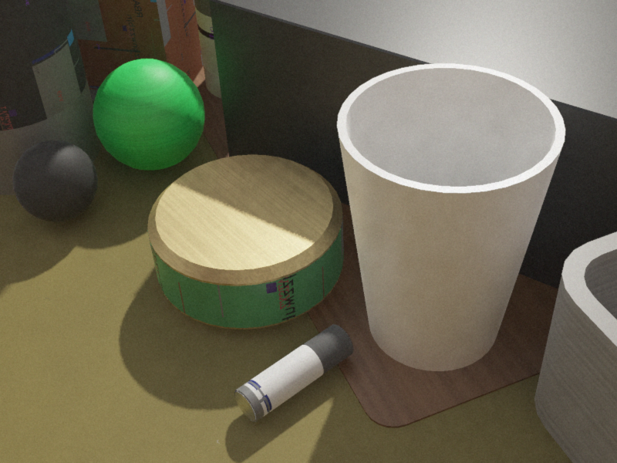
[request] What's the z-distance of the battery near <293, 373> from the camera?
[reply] Approximately 32.8 cm
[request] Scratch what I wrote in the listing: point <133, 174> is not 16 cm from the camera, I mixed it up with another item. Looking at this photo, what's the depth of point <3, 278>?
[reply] Approximately 39.4 cm
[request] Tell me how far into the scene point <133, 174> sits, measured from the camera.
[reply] Approximately 45 cm
